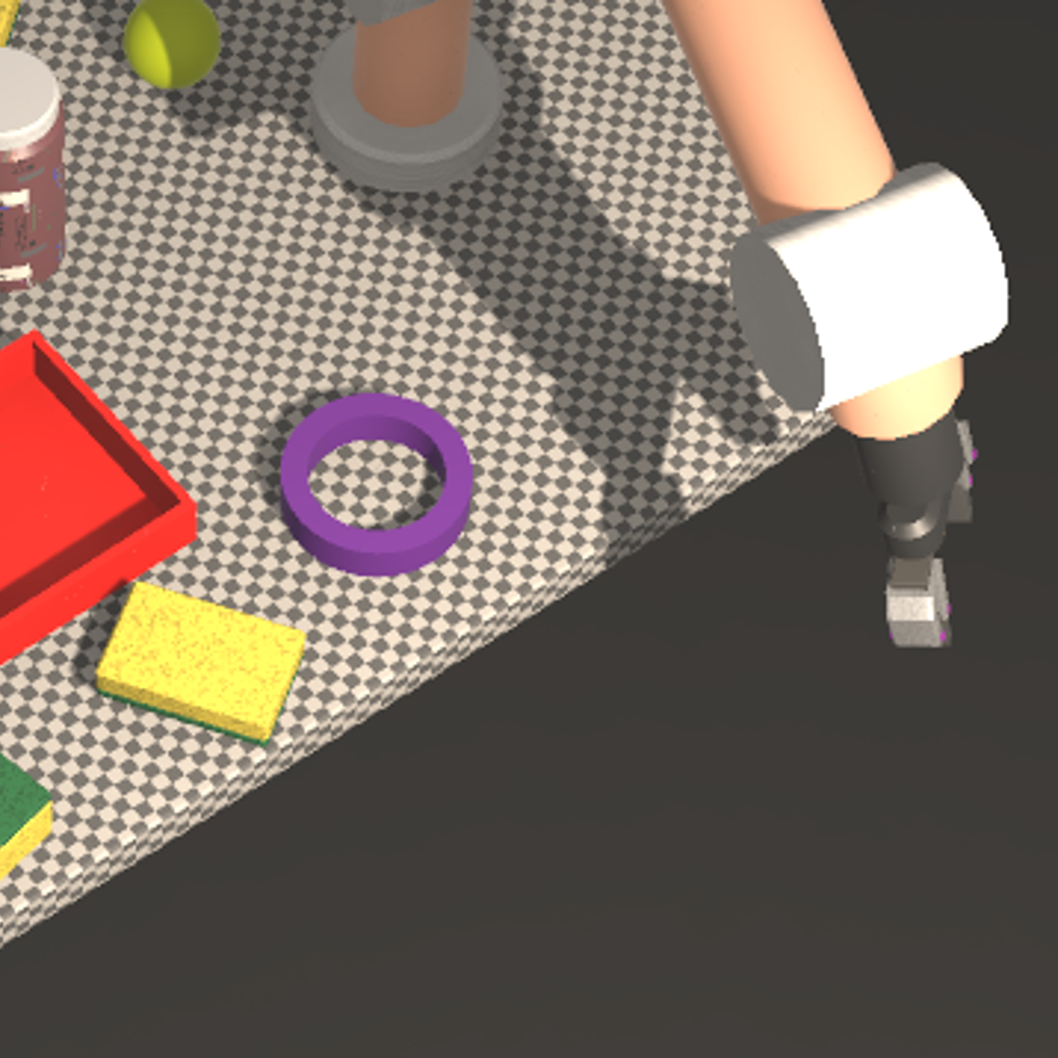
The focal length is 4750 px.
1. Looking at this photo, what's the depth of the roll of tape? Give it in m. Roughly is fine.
2.6
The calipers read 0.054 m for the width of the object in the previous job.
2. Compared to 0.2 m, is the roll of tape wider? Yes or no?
No.
